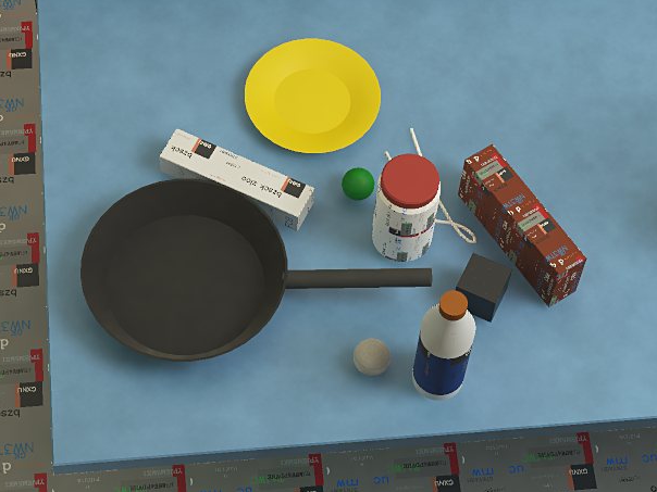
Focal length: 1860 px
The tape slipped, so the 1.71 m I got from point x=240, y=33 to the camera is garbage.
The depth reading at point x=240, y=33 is 2.37 m.
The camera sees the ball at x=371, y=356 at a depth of 2.12 m.
